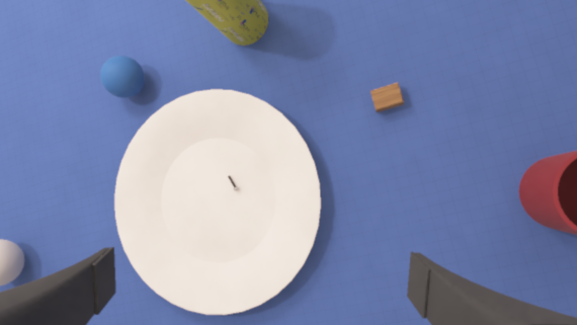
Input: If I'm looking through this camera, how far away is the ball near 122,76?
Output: Roughly 44.7 cm.
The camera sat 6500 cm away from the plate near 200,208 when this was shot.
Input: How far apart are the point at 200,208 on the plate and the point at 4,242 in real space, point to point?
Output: They're about 25.7 cm apart.
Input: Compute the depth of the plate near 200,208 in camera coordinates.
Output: I think there's been a mix-up: it looks like 45.5 cm, not 6500 cm.
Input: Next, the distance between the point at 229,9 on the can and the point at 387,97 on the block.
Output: I get 17.1 cm.
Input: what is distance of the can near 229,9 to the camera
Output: I'd say 37.3 cm.
